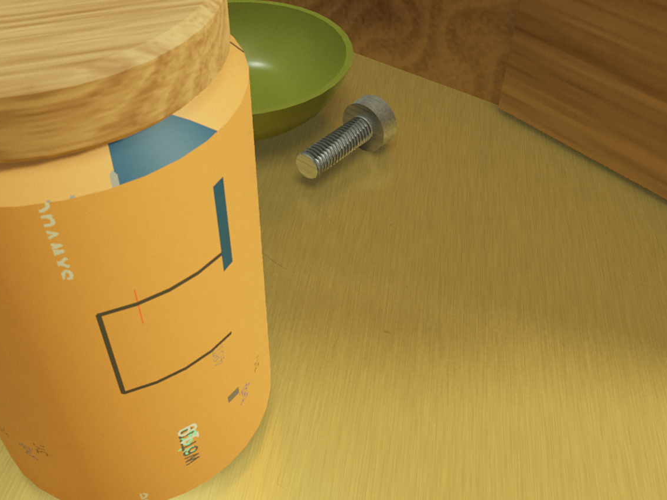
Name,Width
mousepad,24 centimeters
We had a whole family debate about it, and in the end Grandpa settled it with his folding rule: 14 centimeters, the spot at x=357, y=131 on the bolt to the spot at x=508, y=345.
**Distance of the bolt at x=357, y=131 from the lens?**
36.6 centimeters

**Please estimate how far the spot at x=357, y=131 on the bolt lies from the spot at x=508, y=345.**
14 centimeters

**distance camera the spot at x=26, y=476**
24.3 centimeters

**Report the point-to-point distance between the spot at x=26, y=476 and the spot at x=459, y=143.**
26.9 centimeters

